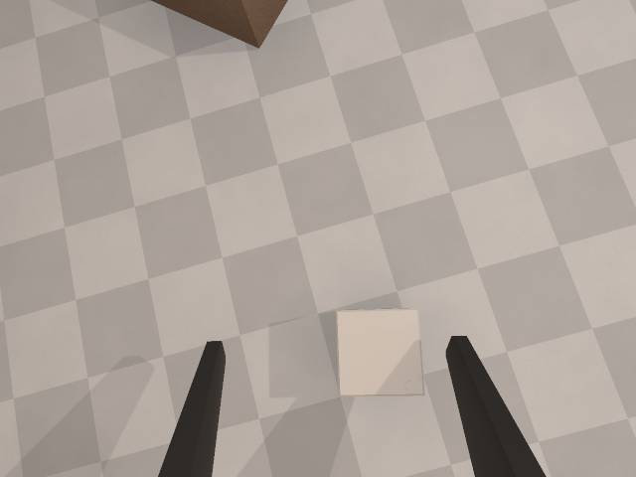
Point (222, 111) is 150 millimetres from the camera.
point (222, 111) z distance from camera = 150 millimetres
